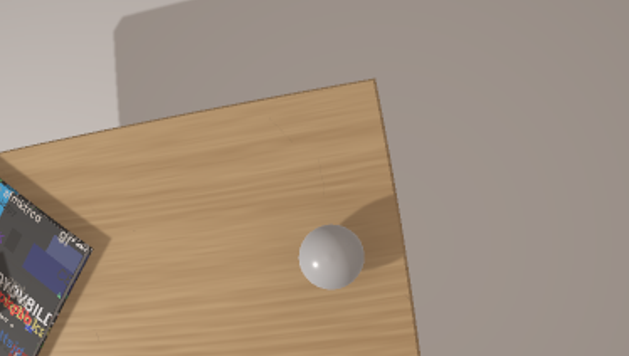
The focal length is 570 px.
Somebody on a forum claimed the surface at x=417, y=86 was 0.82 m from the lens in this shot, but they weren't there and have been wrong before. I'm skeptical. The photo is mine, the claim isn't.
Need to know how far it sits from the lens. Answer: 1.11 m.
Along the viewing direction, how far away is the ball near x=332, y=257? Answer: Looks like 0.31 m.
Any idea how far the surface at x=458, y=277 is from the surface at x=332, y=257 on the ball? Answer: Just about 0.81 m.
